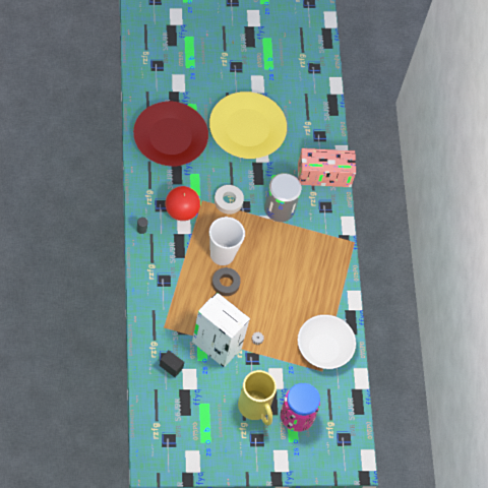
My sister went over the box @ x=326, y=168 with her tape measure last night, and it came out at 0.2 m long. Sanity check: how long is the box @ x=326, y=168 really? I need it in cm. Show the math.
Real size ≈ 20.0 cm, as given
There's nothing to calculate: the length is 20.0 cm.
